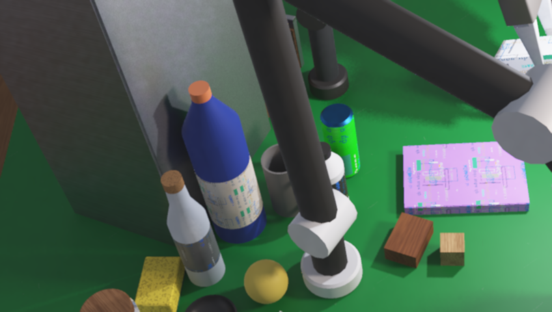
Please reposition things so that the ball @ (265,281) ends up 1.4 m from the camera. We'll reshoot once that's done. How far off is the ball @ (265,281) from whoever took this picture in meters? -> 1.3 m
